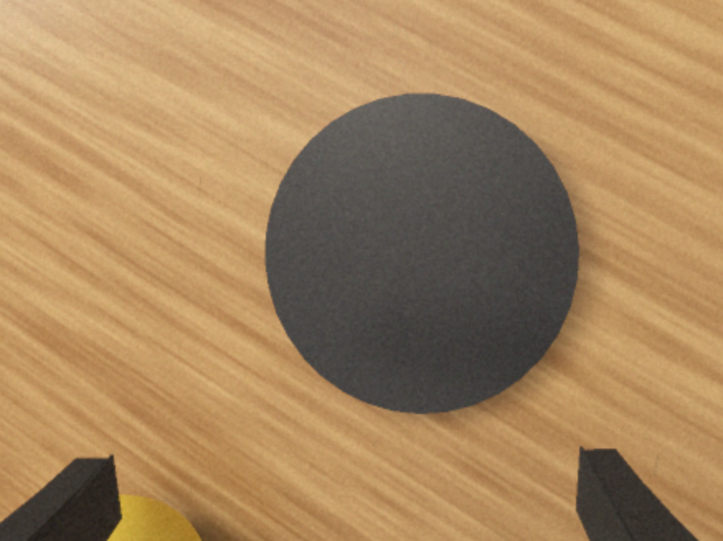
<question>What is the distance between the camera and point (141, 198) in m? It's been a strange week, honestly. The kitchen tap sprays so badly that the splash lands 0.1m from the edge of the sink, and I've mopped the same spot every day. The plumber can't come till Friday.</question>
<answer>Around 0.22m</answer>
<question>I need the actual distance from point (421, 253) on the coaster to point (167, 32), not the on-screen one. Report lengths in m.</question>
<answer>Around 0.11m</answer>
